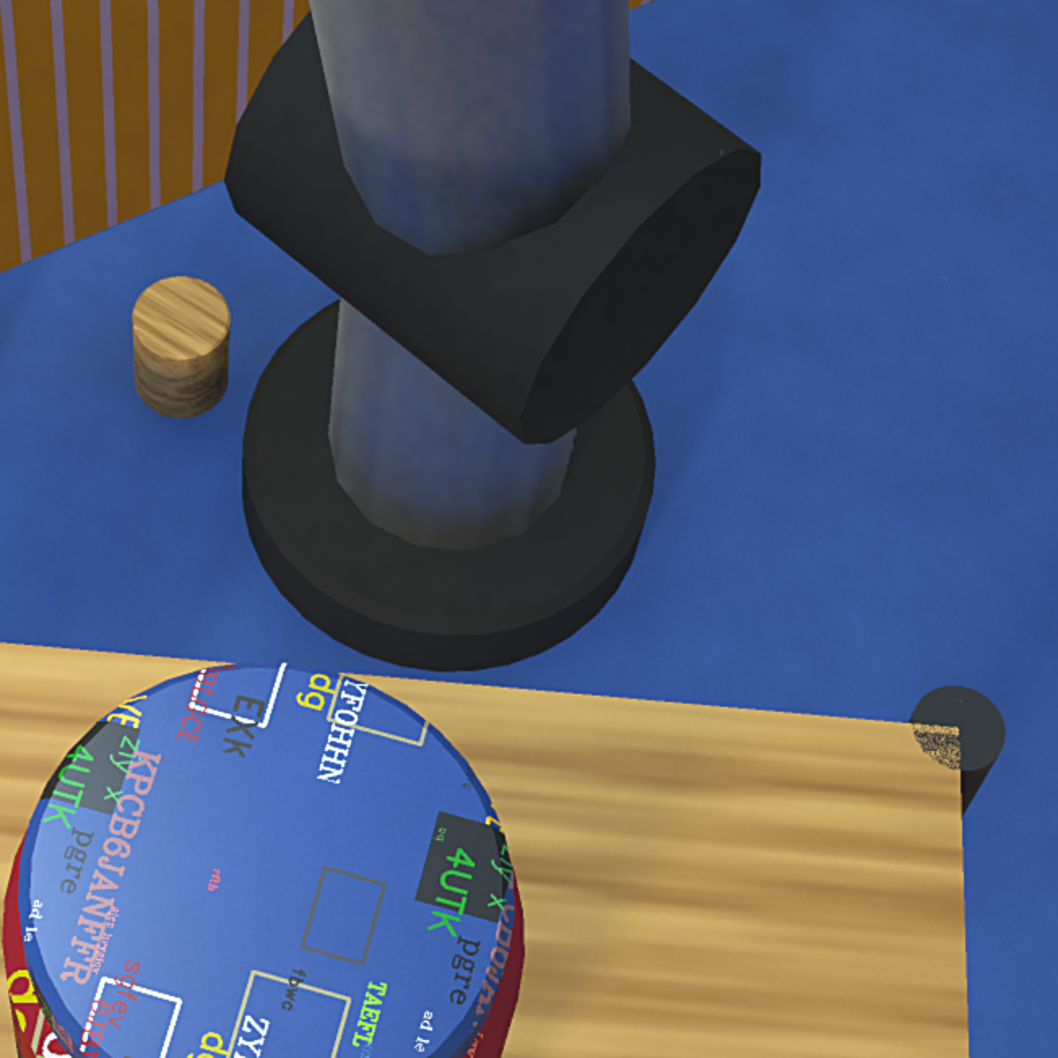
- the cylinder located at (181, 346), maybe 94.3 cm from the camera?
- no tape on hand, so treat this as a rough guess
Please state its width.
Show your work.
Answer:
Depth: about 99.0 cm
Edge pixels: (134, 346), (228, 346)
Apparent span = 228 - 134 = 94 px
Focal length: about 3060 px
Physical span = depth * apparent span / focal length = 99.0 * 94 / 3060 = 3.0 cm
